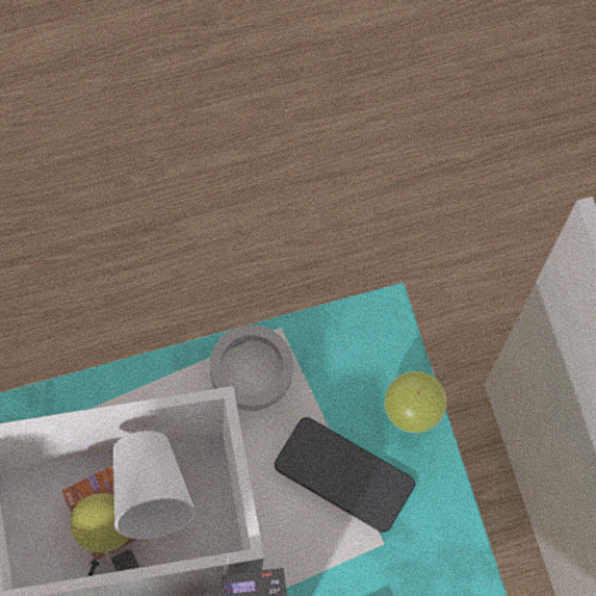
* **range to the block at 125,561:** 2.4 m.
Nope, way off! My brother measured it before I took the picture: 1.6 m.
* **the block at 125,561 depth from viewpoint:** 1.6 m.
